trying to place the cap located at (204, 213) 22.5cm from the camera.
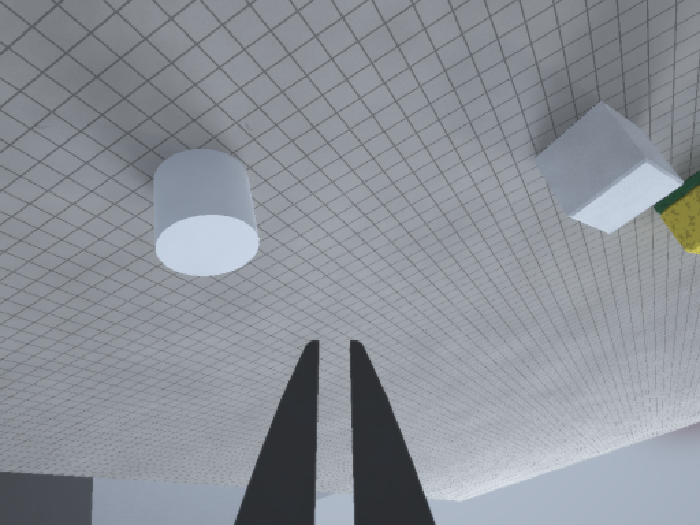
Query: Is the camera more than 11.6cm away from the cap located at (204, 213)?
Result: Yes
